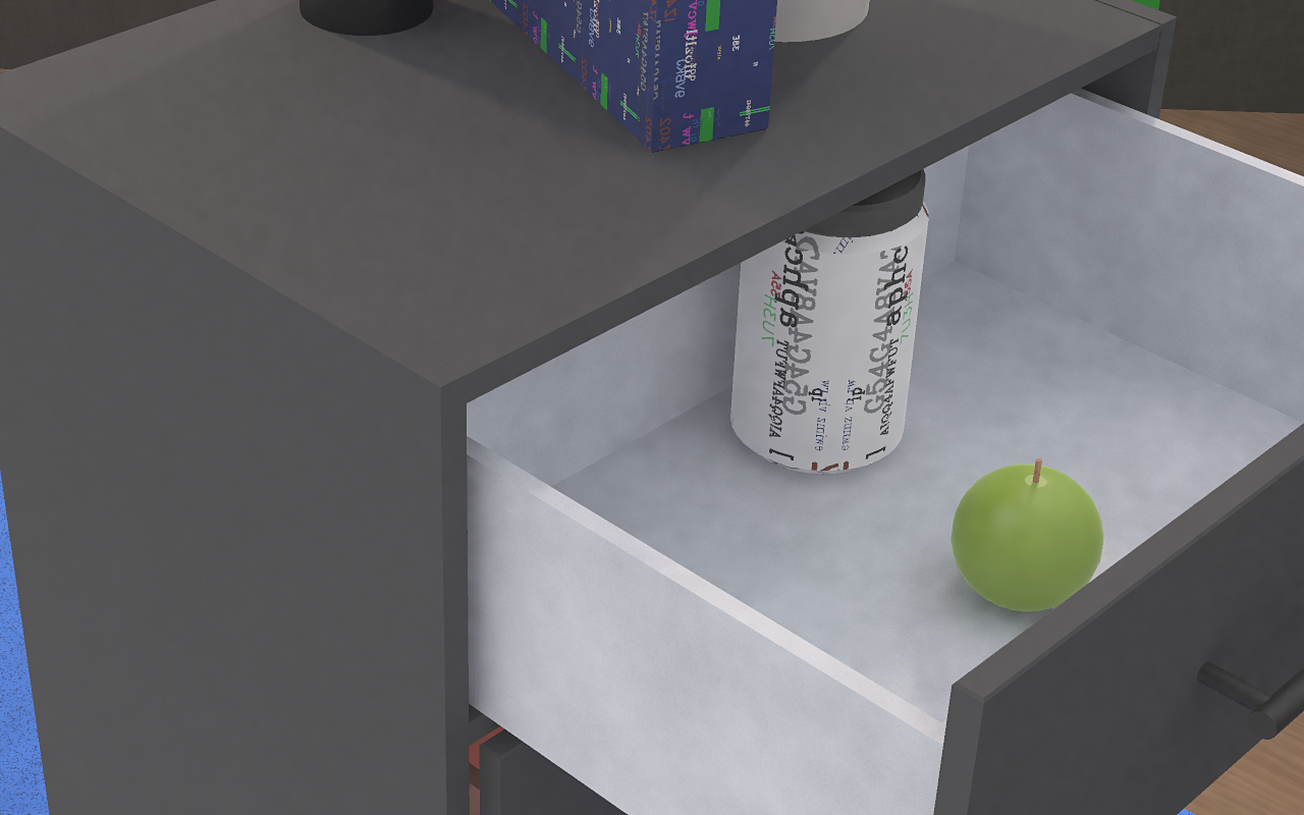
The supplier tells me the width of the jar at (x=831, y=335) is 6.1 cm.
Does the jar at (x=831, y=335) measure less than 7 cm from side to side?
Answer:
yes
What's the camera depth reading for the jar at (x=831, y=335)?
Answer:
The distance between the lens and the jar at (x=831, y=335) is 78.7 cm.
